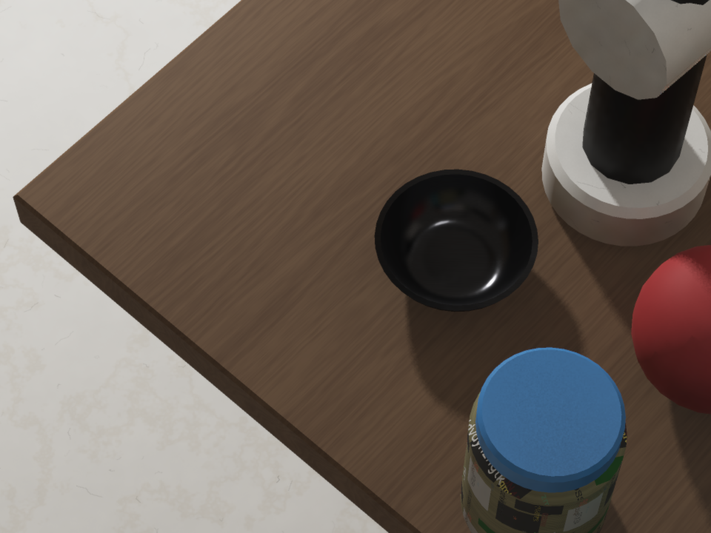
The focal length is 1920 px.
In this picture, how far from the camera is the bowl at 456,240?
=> approximately 38.3in
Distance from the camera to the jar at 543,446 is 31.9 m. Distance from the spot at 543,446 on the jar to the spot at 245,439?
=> approximately 33.8in
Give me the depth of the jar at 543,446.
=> Roughly 31.9in. The 31.9 m figure must have the wrong number or unit.
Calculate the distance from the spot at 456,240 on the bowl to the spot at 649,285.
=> approximately 4.5in
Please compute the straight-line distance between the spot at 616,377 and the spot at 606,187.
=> approximately 3.7in
